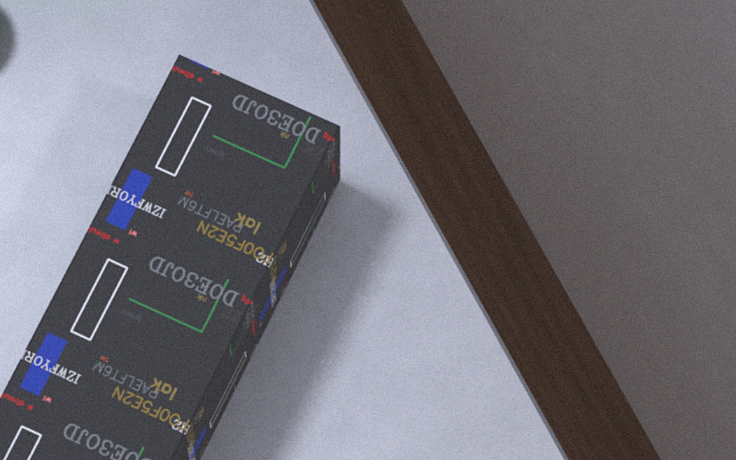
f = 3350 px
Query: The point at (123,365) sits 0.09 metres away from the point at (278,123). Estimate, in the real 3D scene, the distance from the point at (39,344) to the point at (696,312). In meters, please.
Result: 0.62 metres
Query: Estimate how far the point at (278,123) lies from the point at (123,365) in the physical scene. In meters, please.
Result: 0.09 metres
